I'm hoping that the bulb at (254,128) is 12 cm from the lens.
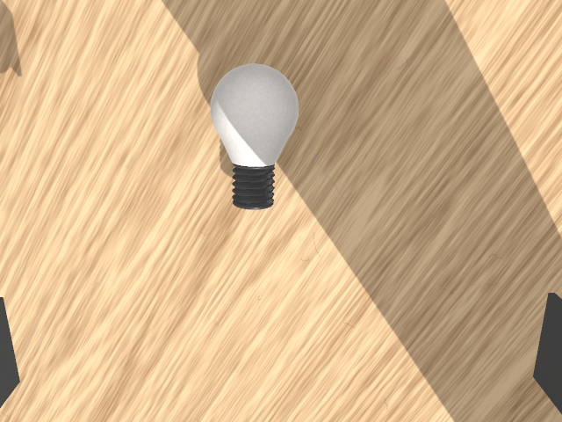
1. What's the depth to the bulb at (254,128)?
Roughly 14.6 cm.
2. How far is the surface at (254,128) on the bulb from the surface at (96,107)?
Estimated: 6.1 cm.
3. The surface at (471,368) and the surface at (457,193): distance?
They're about 7.2 cm apart.
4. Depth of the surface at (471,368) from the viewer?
Estimated at 19.9 cm.
